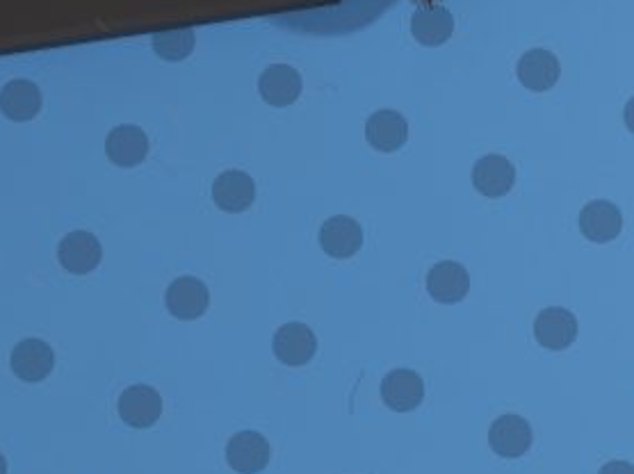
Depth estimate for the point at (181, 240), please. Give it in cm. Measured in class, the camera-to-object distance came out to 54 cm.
It's 54cm away.
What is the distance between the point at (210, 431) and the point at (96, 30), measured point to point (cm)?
I get 8.4cm.
